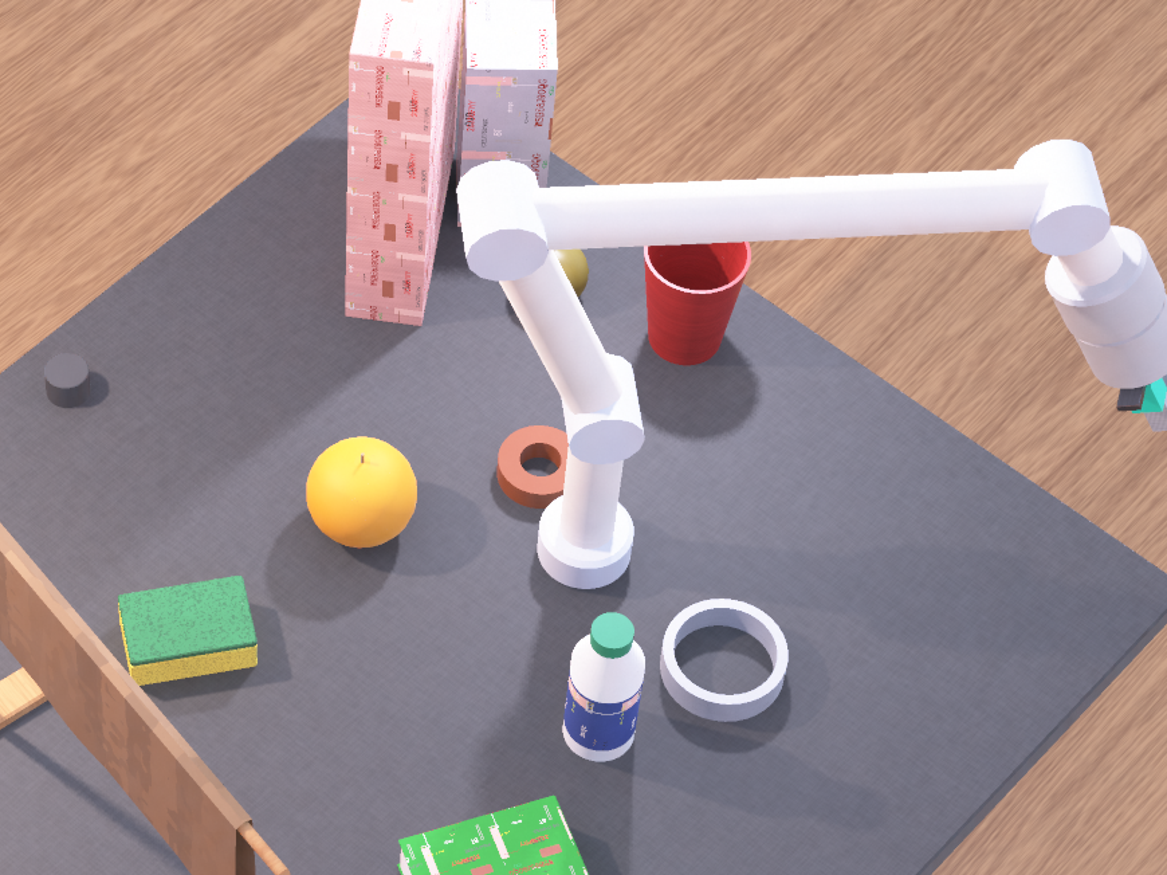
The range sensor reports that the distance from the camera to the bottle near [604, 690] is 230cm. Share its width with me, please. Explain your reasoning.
Depth ≈ 230.0 cm (your figure)
Edges: (569, 681), (639, 691)
Size in pixels = sqrt((639 - 569)^2 + (691 - 681)^2) = 71 px
Focal length ≈ 3260 px
True size = depth * size in pixels / focal length = 230.0 * 71 / 3260 = 5.0 cm
